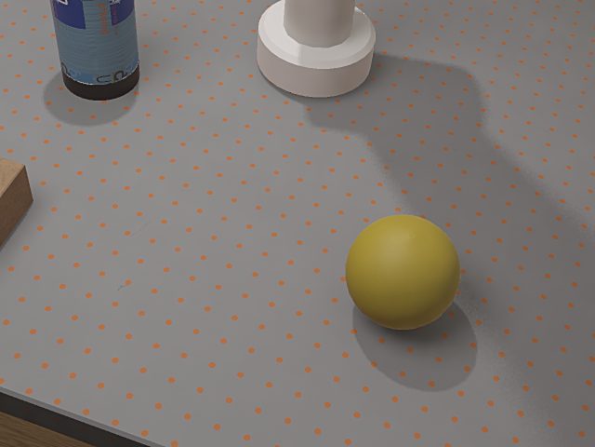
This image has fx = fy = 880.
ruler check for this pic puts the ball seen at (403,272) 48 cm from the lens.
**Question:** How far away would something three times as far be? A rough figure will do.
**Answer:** 144 cm

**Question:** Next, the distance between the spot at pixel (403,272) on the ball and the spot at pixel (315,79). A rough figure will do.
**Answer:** 21 cm

